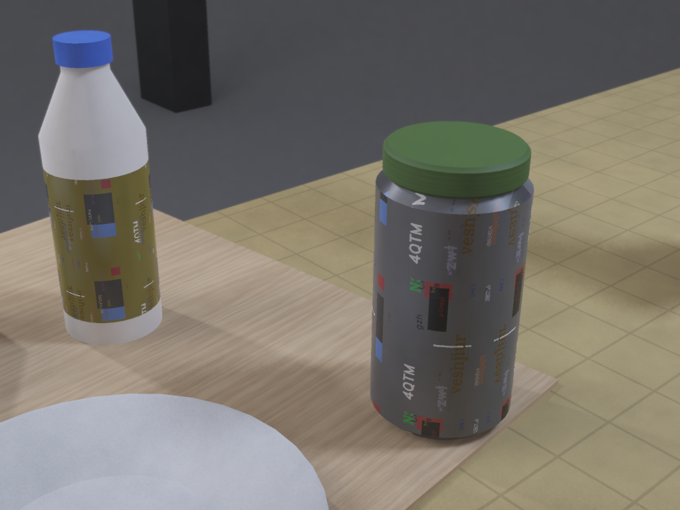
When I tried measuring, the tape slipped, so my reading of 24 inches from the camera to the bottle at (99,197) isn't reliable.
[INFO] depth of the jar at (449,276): 16.4 inches.
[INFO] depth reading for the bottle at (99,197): 19.8 inches.
